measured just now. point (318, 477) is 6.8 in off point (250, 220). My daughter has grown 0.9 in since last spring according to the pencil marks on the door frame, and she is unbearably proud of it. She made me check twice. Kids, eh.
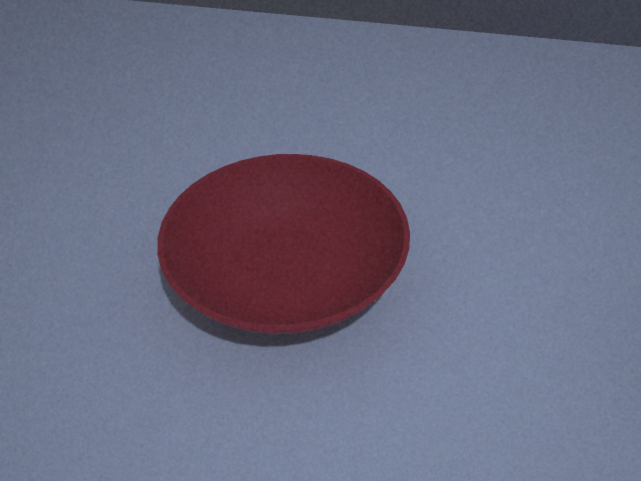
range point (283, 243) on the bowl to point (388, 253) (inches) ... 2.8
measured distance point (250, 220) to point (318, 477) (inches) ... 6.8
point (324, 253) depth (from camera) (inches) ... 13.5
